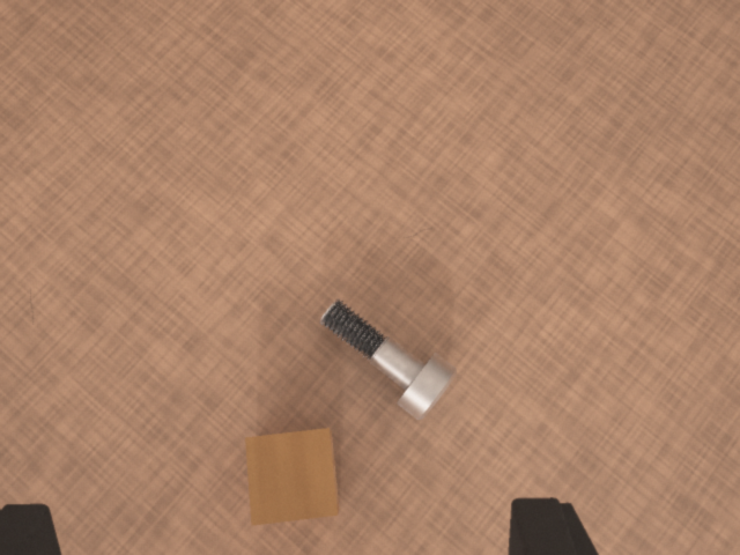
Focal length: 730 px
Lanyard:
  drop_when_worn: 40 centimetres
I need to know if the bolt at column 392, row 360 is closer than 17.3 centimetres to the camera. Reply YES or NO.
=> NO
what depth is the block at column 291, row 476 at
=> 19.5 centimetres
